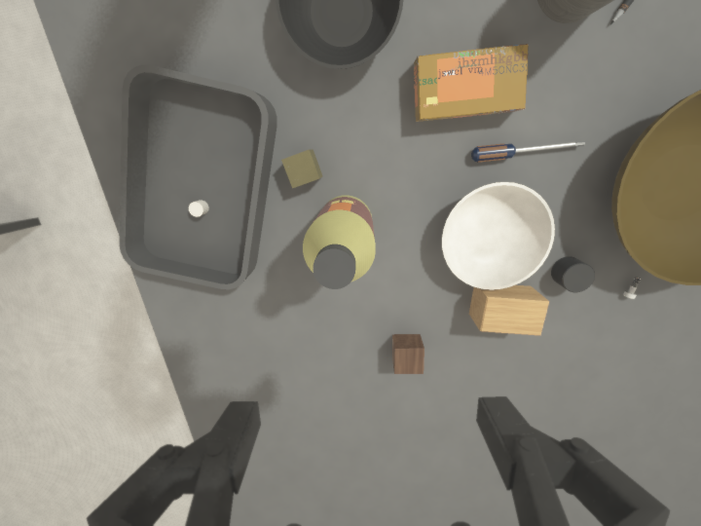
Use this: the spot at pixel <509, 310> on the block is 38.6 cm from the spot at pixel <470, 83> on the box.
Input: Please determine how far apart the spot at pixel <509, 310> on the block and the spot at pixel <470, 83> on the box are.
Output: 38.6 cm
